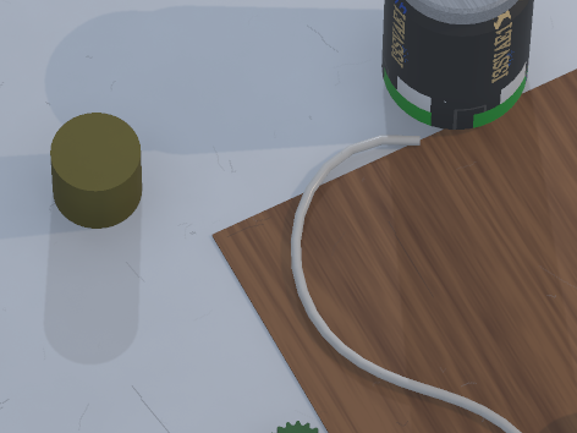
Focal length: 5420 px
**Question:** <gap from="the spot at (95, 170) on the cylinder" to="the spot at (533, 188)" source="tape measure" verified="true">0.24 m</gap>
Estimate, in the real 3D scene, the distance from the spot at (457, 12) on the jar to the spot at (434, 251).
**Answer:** 0.14 m

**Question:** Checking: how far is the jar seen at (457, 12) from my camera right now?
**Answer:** 2.85 m

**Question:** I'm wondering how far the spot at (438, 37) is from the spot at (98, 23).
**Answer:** 0.22 m

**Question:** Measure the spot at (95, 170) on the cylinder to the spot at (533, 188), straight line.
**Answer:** 0.24 m

